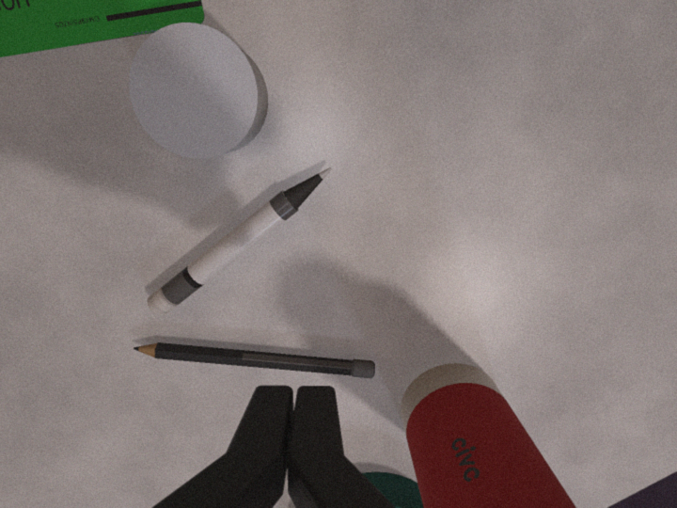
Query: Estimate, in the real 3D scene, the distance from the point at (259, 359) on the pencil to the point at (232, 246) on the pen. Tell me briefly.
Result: Estimated: 5.1 centimetres.
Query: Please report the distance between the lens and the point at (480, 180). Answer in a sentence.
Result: The depth is 16.4 centimetres.
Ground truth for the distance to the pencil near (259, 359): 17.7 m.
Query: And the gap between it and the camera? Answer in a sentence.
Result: I think there's been a mix-up: it looks like 17.7 centimetres, not 17.7 m.
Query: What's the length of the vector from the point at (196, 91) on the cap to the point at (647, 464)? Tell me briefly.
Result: Somewhere around 26.2 centimetres.
